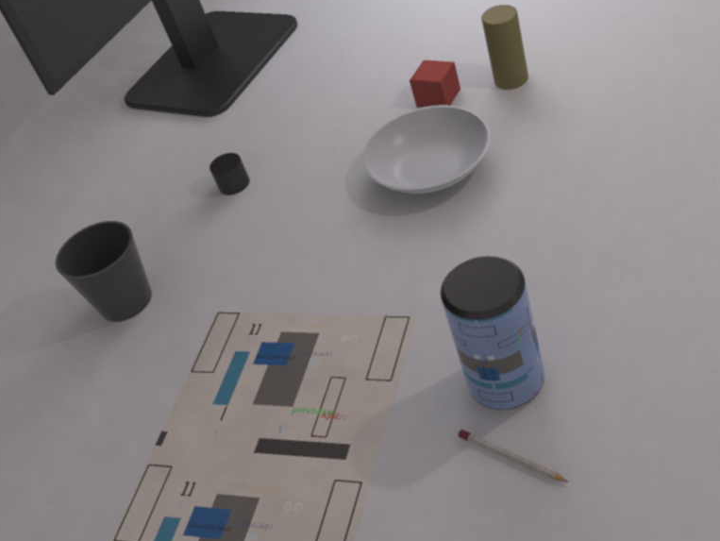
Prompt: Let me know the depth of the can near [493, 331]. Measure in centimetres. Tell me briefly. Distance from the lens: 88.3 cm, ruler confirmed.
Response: That's given as 88.3 cm.

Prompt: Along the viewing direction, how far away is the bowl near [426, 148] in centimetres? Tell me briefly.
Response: The camera is 127.7 cm from the bowl near [426, 148].

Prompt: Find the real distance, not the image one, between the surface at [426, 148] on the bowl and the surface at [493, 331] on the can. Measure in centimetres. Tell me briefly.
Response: Straight line: 44.8 cm.

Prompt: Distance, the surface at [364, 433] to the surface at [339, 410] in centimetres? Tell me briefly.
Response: 4.4 cm

